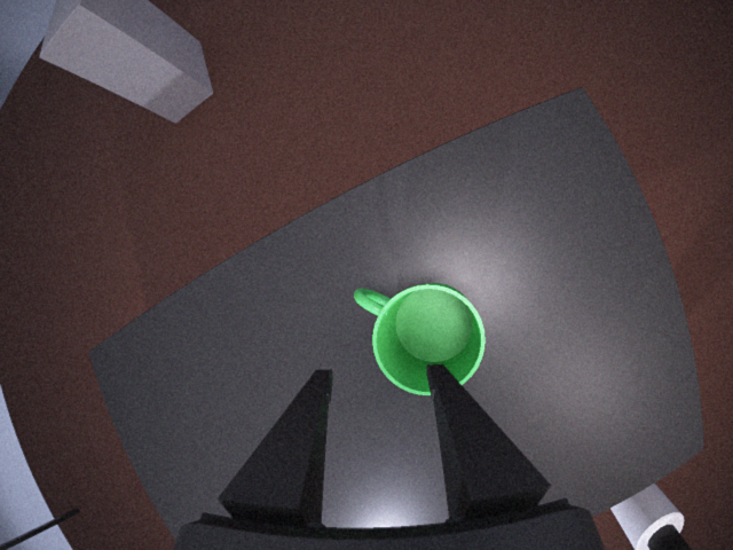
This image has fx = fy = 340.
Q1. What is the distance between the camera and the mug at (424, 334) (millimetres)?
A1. 367

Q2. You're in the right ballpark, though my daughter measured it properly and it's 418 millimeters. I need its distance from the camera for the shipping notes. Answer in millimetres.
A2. 418

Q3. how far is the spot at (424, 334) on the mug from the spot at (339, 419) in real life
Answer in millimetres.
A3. 174

